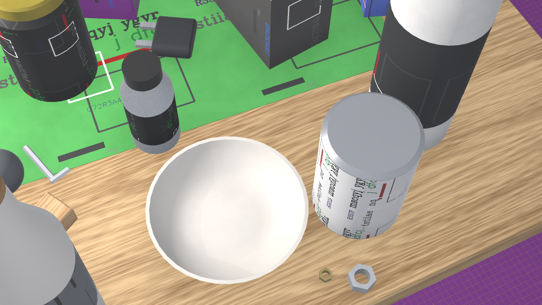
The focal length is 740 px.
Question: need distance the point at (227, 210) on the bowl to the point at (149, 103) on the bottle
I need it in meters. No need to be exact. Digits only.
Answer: 0.11

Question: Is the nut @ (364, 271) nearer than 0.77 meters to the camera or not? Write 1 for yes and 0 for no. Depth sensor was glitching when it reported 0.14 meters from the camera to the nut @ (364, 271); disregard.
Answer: 1

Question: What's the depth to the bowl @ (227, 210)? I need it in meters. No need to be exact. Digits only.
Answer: 0.61

